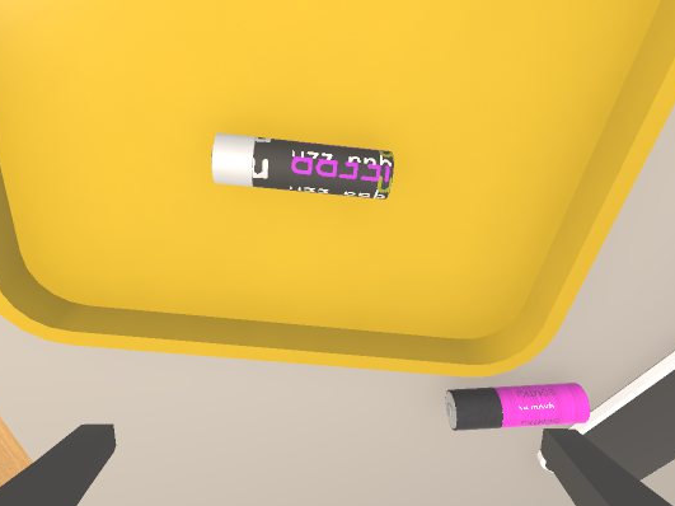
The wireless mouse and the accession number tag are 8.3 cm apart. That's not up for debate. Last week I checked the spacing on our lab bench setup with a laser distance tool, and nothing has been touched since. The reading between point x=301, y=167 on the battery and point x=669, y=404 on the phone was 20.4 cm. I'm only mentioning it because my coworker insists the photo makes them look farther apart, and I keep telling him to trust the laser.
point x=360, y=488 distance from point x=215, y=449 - 8.2 cm
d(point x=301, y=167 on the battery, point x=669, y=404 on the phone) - 20.4 cm
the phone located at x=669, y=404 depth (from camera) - 20.3 cm
